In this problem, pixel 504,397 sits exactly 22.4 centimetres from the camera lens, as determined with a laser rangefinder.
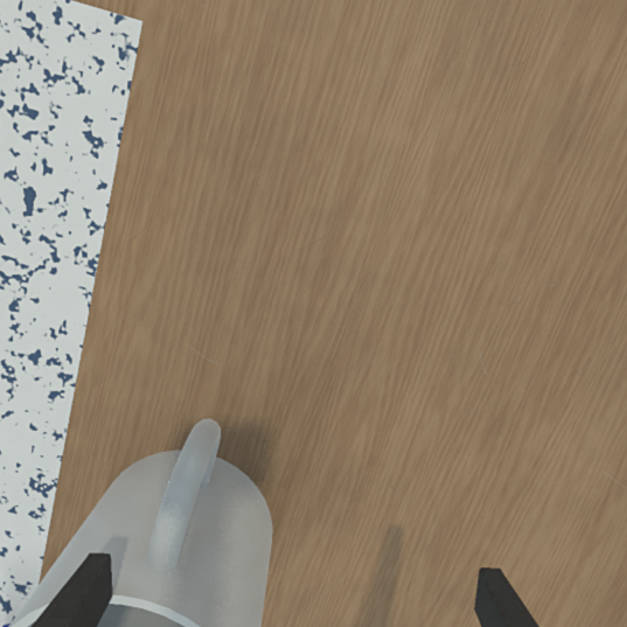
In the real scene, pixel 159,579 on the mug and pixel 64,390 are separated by 10.5 centimetres, point to point.
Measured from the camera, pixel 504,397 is 22.4 centimetres away.
